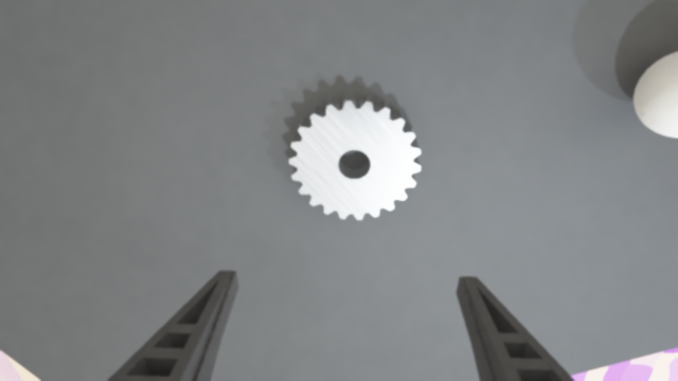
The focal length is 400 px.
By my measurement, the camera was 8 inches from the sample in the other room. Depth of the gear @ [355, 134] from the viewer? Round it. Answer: 6 inches
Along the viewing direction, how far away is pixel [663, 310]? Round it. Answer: 8 inches
